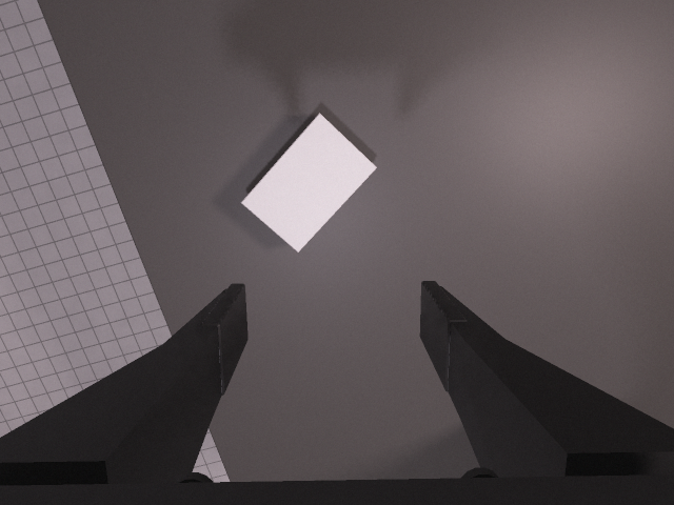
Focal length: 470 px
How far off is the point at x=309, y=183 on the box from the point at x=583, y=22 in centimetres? Roughly 29cm
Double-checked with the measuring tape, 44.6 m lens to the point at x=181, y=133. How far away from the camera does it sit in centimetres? Roughly 44.6cm. The 44.6 m figure must have the wrong number or unit.
